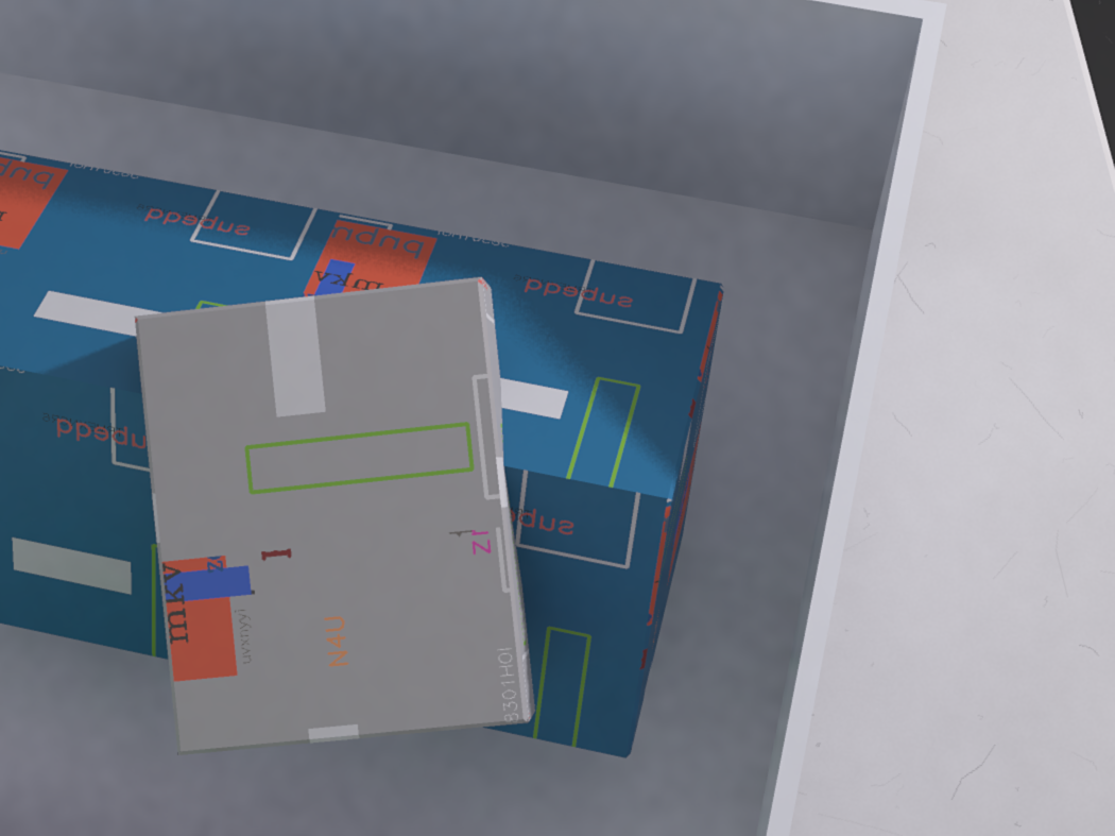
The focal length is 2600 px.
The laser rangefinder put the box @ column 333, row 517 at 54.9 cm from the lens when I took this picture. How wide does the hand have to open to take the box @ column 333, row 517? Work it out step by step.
Depth ≈ 54.9 cm (your figure)
Edge pixels: (157, 534), (507, 499)
Size in pixels = sqrt((507 - 157)^2 + (534 - 499)^2) = 352 px
True size = depth * size in pixels / focal length = 54.9 * 352 / 2600 = 7.4 cm
